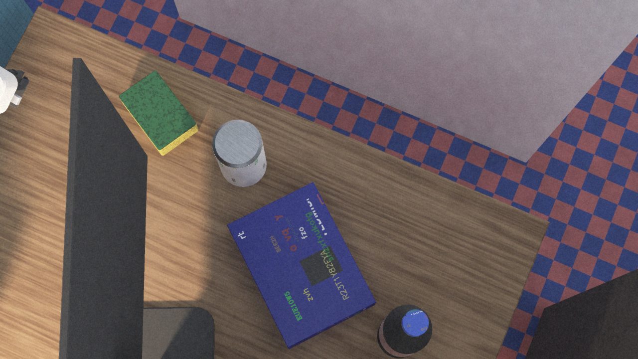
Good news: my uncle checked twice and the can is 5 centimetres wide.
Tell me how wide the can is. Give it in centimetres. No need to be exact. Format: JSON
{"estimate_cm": 5}
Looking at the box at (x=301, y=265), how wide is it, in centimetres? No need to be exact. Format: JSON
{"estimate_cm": 10}
